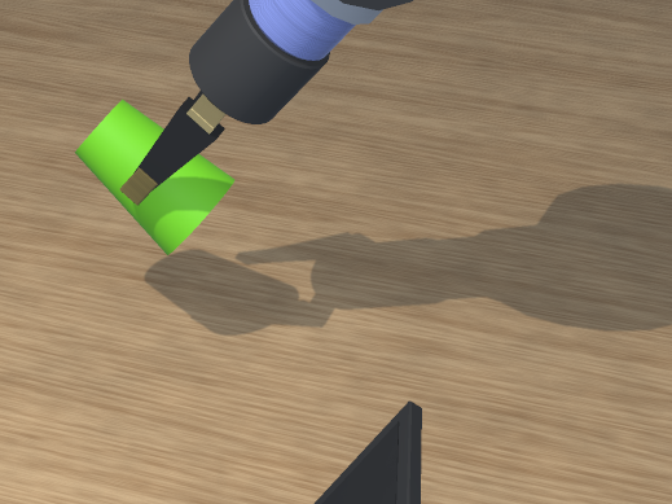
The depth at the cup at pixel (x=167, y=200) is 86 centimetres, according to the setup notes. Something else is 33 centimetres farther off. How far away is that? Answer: 119 centimetres
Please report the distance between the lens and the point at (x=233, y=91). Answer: 80.6 centimetres
